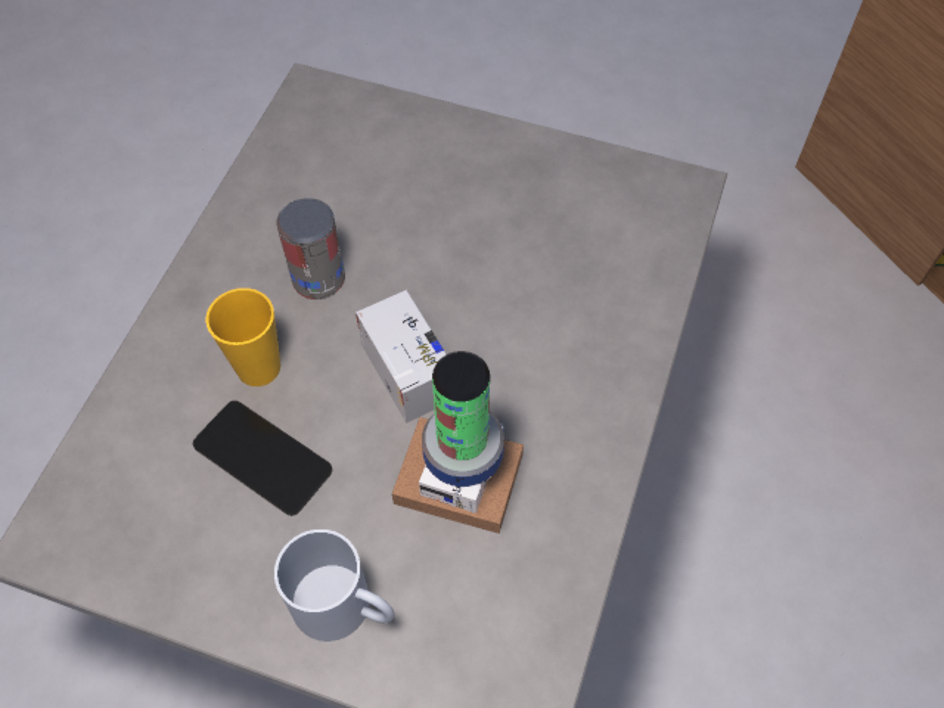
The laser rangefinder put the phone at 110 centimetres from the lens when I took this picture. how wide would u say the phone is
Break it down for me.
Distance from the camera: about 110.0 cm (your figure)
Edge pixels: (243, 484), (281, 429)
Span in pixels = sqrt((281 - 243)^2 + (484 - 429)^2) = 67 px
Focal length: about 1010 px
True span = distance from the camera * span in pixels / focal length = 110.0 * 67 / 1010 = 7.3 cm
